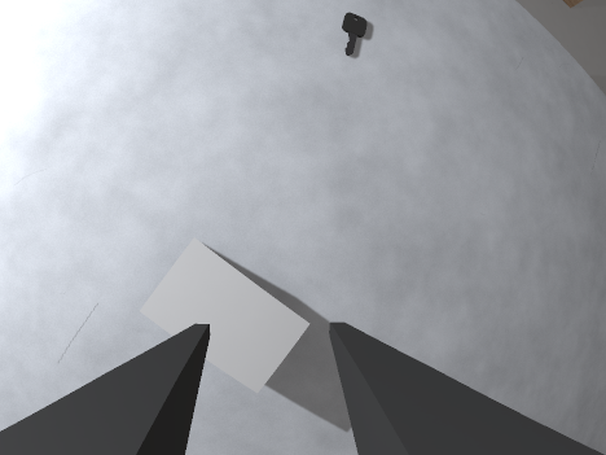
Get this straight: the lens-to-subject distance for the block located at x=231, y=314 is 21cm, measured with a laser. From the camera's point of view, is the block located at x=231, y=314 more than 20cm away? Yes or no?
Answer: Yes.
